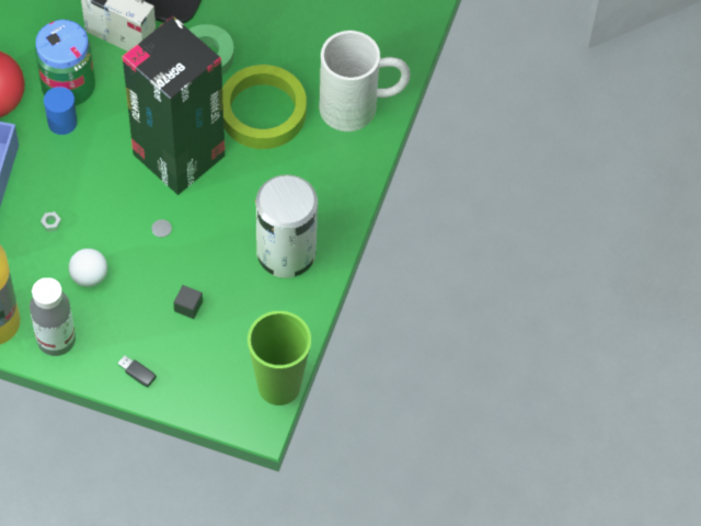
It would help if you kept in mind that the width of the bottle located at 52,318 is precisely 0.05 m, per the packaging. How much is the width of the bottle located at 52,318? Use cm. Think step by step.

Actual size: about 5.0 cm, as given
Answer: 5.0 cm
